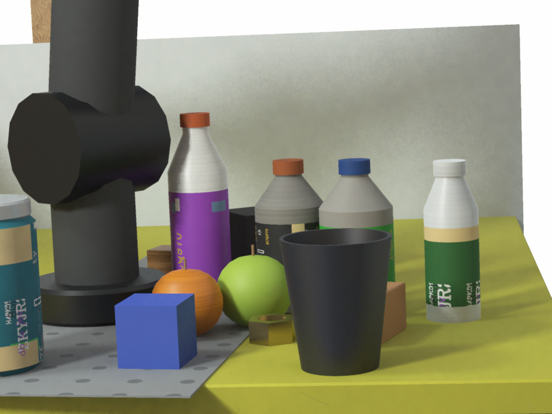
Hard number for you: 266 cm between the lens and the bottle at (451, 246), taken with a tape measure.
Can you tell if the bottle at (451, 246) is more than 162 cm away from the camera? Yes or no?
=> Yes.
